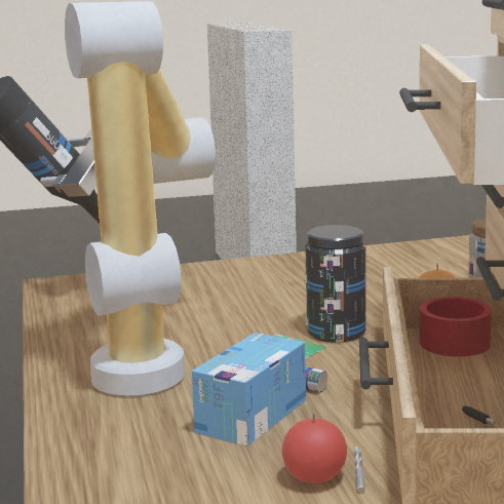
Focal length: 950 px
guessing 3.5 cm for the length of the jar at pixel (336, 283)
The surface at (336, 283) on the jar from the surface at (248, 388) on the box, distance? About 29.9 cm
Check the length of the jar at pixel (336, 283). About 15.9 cm
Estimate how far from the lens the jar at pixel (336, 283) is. About 127.3 cm
